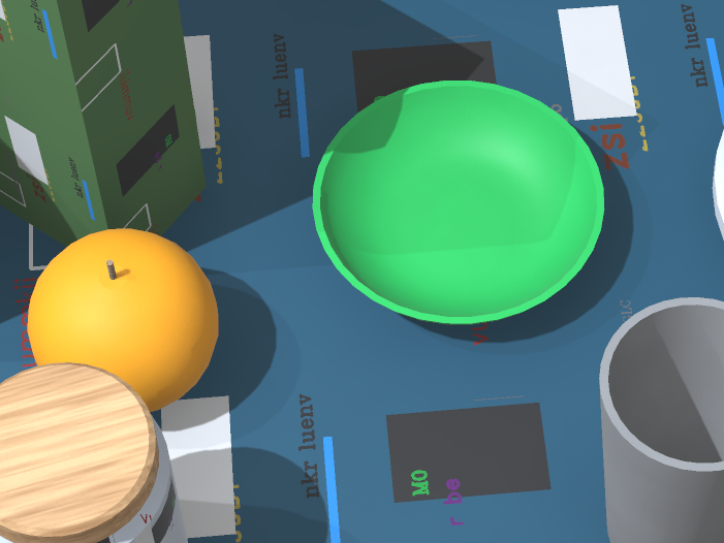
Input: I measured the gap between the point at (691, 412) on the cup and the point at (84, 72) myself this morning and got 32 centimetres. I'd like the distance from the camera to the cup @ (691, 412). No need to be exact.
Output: 105 centimetres.
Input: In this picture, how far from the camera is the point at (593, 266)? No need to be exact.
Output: 116 centimetres.
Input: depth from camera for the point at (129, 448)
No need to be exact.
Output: 96 centimetres.
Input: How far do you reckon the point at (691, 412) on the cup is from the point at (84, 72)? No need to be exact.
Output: 32 centimetres.
